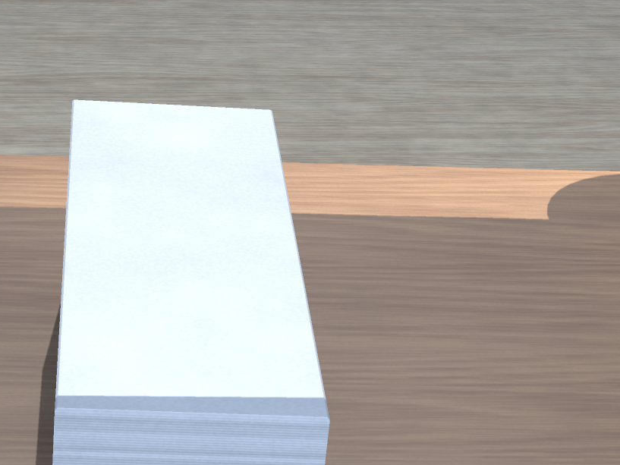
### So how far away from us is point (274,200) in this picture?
around 0.402 meters

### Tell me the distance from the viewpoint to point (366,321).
around 0.461 meters

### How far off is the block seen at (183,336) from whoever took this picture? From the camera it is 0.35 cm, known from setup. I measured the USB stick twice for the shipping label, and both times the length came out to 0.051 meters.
That 0.35 cm doesn't fit this picture. I'd estimate 0.346 meters.

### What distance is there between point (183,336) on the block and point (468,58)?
around 3.901 meters

